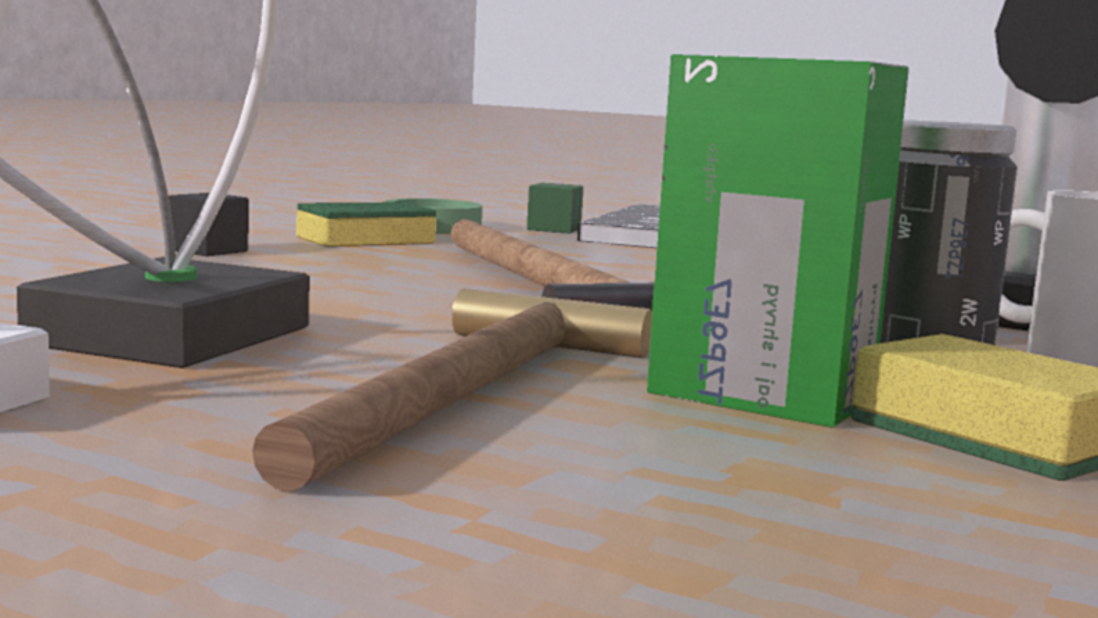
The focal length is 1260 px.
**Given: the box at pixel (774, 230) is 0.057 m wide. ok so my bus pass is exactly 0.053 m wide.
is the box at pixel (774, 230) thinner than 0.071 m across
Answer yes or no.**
Yes

